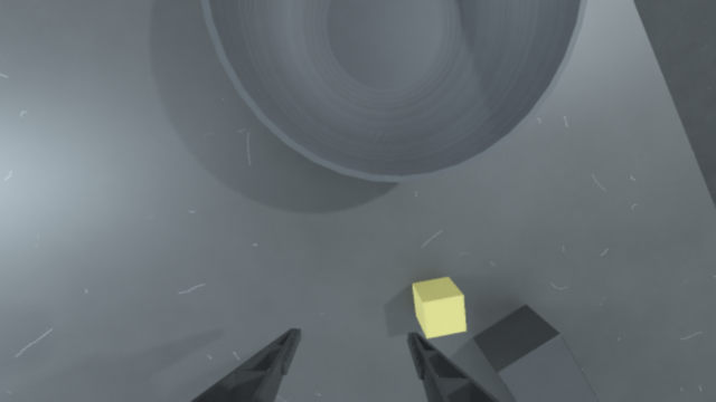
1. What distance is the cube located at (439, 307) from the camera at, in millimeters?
175
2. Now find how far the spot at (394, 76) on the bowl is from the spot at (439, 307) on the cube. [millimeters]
143
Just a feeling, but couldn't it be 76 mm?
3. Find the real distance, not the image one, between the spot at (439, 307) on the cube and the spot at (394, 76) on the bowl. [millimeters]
143
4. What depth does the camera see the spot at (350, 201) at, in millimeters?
183
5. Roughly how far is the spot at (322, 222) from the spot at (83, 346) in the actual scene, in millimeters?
182
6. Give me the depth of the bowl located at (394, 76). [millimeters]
165
